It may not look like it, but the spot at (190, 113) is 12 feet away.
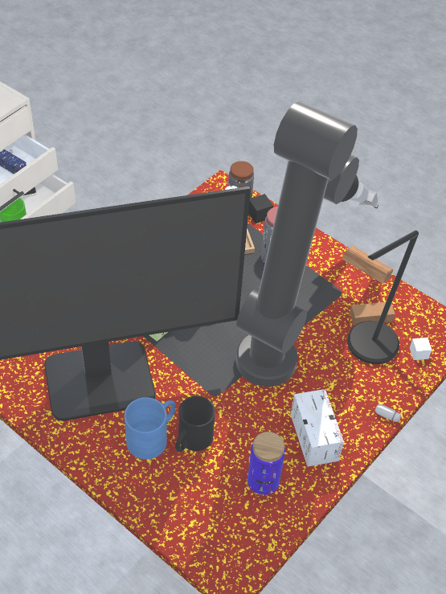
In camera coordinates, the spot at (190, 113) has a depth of 12 feet.
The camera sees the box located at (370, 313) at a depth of 6.6 feet.
